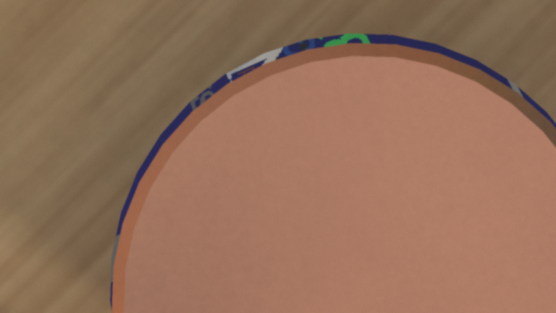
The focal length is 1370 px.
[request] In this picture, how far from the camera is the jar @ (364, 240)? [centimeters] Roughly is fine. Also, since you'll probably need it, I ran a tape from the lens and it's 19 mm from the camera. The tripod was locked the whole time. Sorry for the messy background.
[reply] That 19 mm doesn't fit this picture. I'd estimate 19 centimeters.
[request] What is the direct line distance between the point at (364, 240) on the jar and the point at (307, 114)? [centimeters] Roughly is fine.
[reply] 2 centimeters
